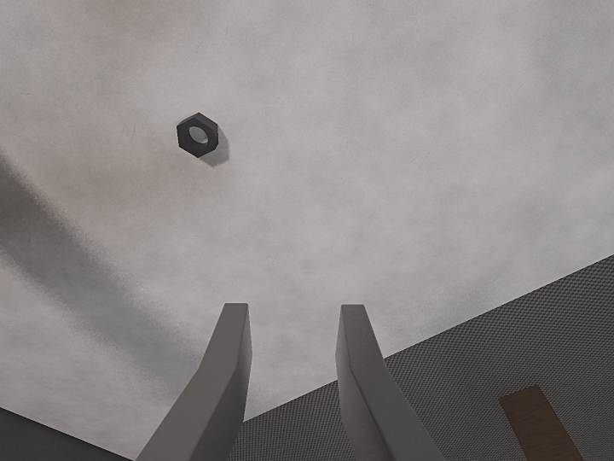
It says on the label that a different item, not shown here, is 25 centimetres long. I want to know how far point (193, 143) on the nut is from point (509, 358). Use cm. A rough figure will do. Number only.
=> 218
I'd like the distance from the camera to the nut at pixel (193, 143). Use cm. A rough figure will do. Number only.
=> 25
